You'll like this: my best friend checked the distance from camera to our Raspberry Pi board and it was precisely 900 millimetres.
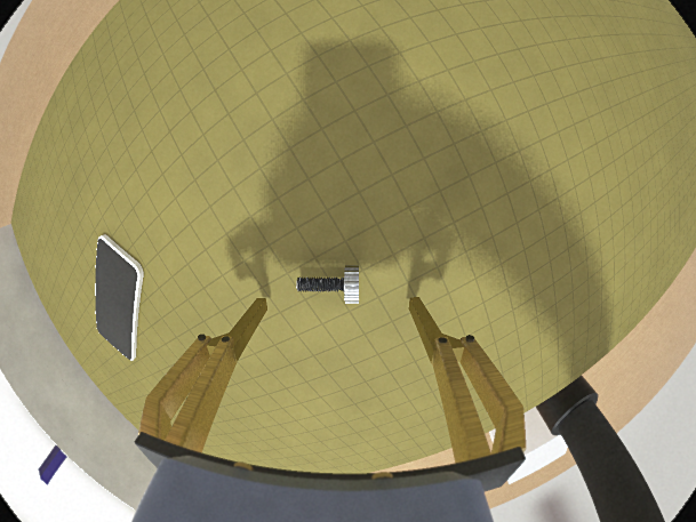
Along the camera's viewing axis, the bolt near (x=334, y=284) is 162 millimetres out.
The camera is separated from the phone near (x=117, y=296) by 182 millimetres.
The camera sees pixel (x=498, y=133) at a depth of 139 millimetres.
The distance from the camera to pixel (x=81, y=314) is 207 millimetres.
